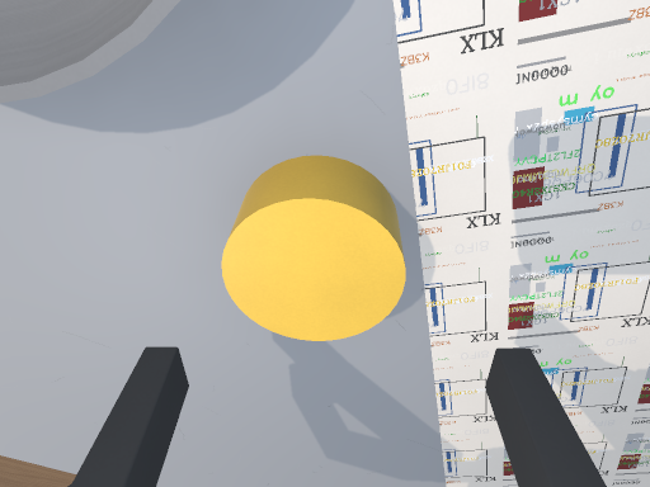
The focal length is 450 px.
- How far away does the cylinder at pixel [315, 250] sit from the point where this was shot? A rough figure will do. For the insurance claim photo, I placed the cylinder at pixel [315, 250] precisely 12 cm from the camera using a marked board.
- 12 cm
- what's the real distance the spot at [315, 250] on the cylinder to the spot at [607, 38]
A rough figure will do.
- 9 cm
